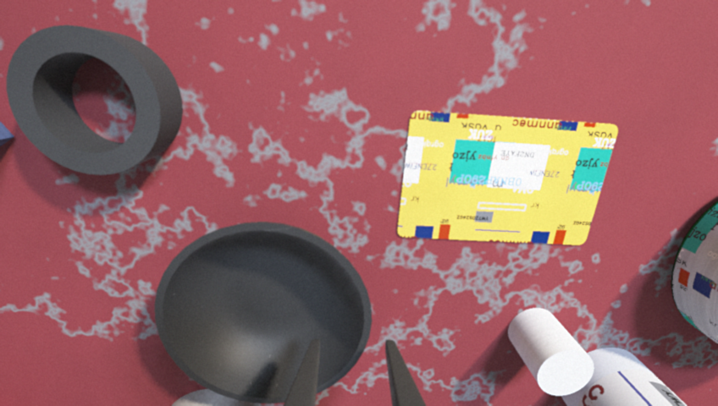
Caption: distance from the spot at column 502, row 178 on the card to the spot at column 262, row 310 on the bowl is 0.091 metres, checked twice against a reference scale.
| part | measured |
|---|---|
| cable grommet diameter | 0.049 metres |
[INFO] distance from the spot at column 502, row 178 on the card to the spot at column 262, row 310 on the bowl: 0.091 metres
